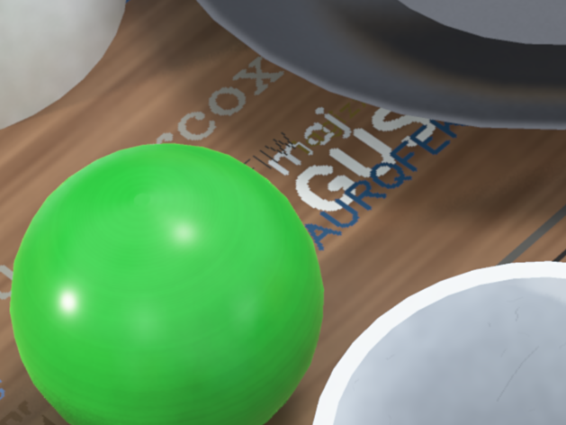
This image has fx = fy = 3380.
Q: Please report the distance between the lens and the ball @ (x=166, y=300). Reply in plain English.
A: Its depth is about 584 mm.
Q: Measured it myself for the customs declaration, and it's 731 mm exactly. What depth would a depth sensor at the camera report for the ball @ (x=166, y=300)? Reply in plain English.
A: 731 mm, as you mentioned.
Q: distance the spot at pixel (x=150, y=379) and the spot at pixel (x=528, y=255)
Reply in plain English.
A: 116 mm
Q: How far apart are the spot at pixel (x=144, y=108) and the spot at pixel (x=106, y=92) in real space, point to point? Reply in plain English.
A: 12 mm
